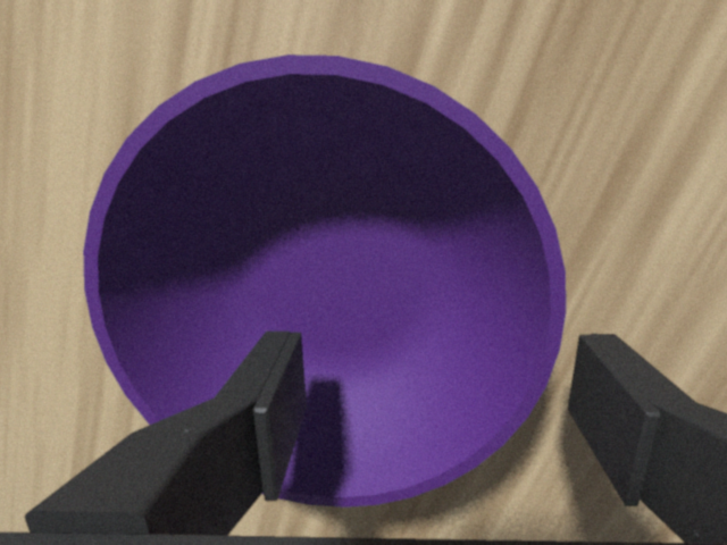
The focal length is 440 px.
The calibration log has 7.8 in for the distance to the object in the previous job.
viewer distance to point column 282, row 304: 4.6 in
